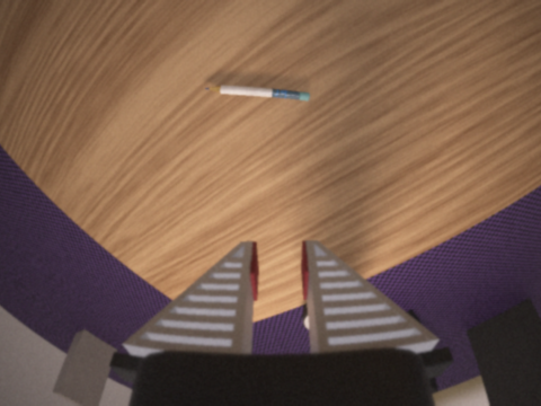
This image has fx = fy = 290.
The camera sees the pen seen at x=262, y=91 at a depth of 24.4 cm.
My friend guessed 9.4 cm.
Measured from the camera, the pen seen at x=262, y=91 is 24.4 cm away.
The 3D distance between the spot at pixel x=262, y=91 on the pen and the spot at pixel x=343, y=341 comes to 21.8 cm.
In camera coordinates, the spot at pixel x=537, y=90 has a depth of 20.9 cm.
